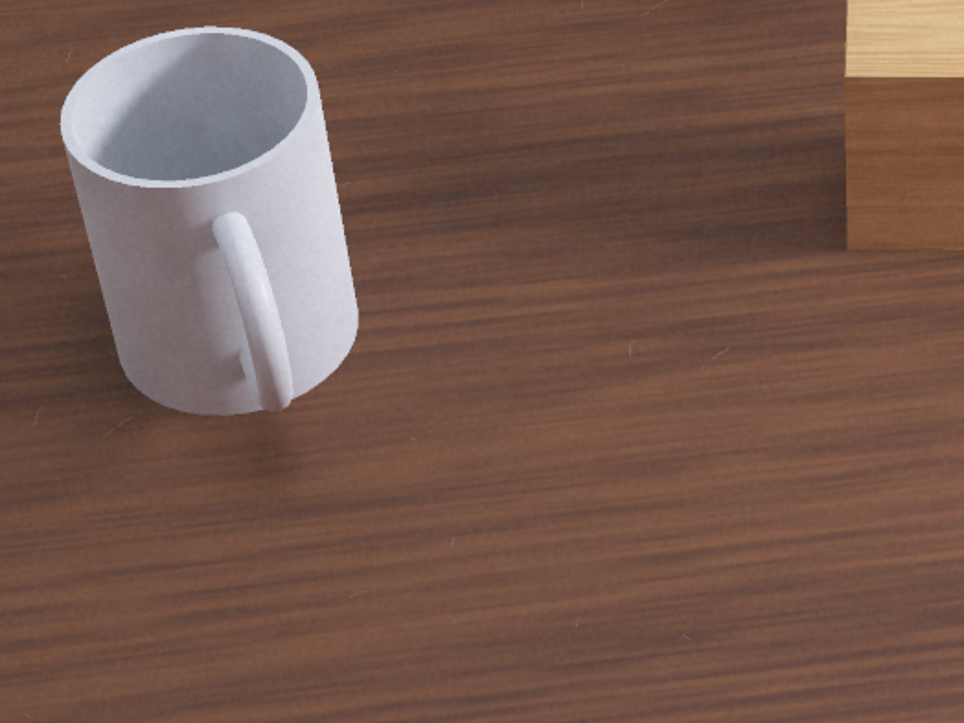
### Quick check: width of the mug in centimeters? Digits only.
7

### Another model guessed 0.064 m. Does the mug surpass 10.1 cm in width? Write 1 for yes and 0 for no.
0

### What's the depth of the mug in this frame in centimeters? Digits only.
77.4

